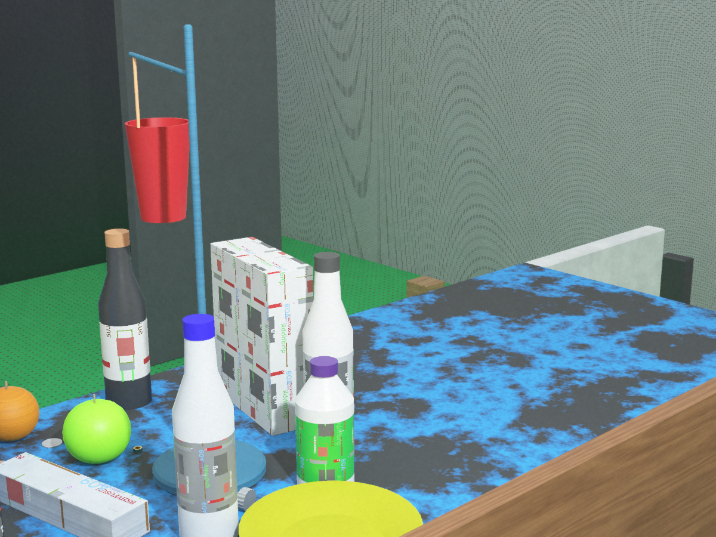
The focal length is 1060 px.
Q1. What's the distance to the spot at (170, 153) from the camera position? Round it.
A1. 120 cm

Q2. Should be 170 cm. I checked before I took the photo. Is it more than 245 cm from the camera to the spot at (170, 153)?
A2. no

